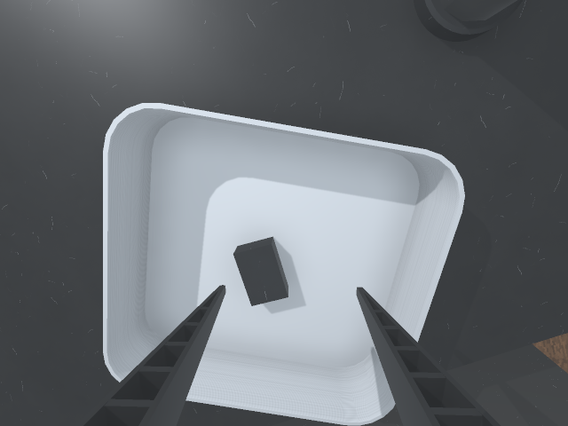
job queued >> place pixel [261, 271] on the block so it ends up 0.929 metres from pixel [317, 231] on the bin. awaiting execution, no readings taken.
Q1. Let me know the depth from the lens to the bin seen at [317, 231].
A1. 0.292 metres.

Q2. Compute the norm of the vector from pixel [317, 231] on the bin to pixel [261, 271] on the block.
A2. About 0.073 metres apart.

